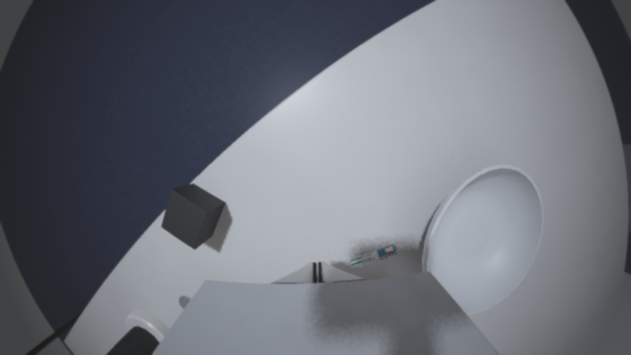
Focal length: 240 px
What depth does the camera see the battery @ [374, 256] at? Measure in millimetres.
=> 207 mm.
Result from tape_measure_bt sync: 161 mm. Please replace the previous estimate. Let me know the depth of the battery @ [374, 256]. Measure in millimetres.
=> 161 mm.
